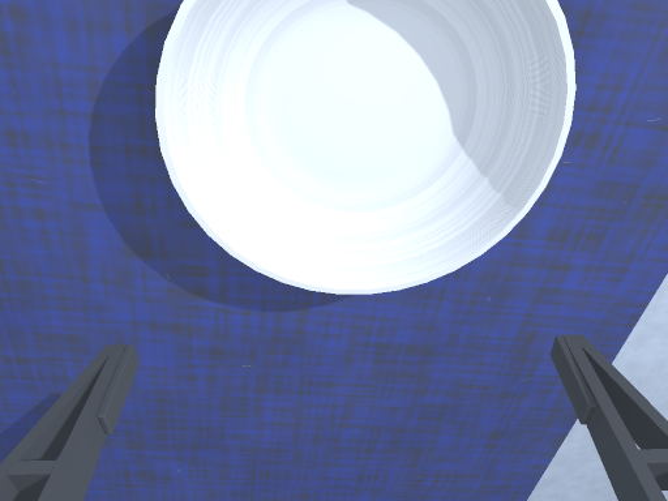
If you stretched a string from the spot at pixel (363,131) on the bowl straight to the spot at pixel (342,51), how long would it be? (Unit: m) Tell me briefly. The distance is about 0.035 metres.
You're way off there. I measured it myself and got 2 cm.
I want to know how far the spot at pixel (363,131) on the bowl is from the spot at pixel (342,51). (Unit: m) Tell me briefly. According to the information above, 0.02 metres.
